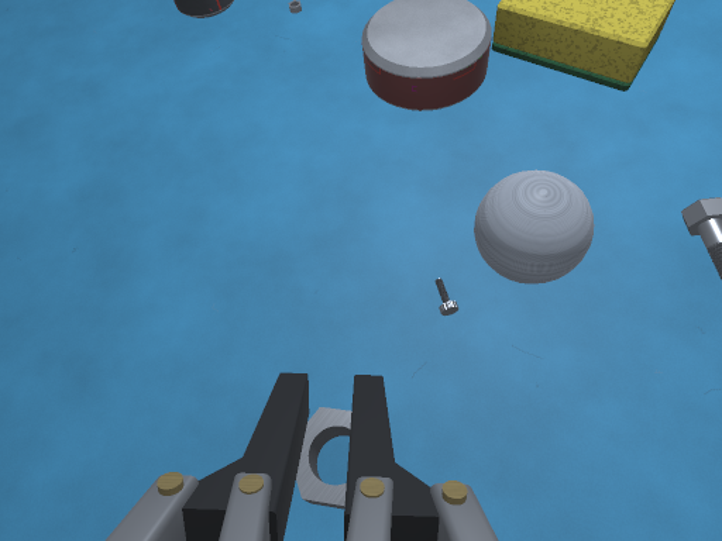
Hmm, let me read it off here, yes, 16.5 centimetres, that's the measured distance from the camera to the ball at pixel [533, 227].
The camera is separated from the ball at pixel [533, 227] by 16.5 centimetres.
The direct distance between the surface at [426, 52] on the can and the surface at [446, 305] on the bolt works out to 12 centimetres.
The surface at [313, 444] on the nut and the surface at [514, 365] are 7.5 centimetres apart.
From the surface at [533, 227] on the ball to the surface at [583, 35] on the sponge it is 12.2 centimetres.
